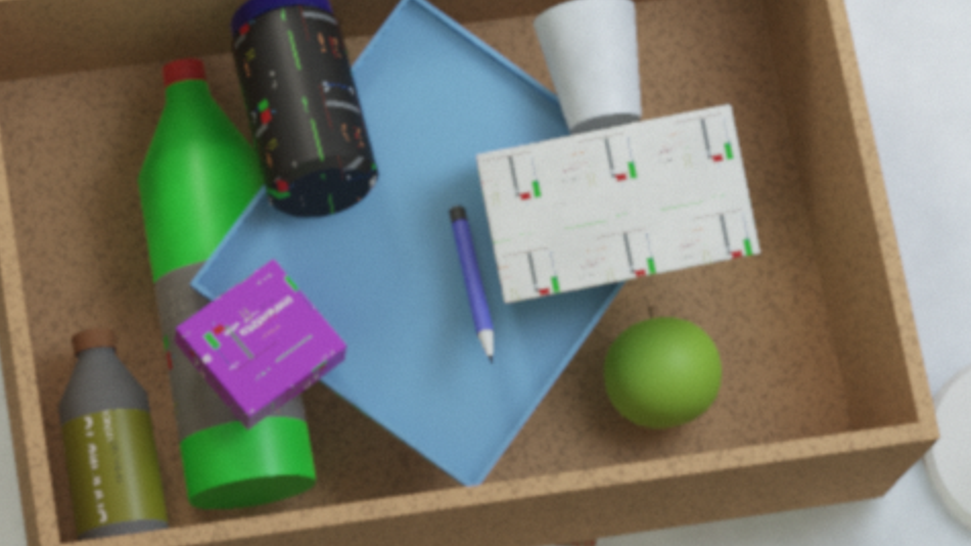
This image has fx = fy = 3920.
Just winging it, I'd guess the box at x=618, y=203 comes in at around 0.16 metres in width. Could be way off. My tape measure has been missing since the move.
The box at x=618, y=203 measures 0.1 metres across.
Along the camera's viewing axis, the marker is 2.65 metres out.
